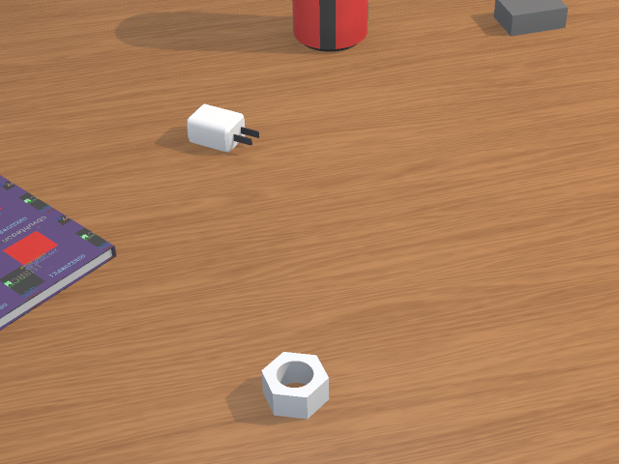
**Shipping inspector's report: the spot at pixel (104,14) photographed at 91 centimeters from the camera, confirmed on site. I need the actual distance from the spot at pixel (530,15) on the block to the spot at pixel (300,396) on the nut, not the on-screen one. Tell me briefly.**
Straight line: 43.4 centimeters.

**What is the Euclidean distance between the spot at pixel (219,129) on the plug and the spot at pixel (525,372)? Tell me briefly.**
Straight line: 27.2 centimeters.

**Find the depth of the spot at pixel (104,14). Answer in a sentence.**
The depth is 91 centimeters.

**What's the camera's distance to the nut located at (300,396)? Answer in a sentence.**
It's 55.1 centimeters away.

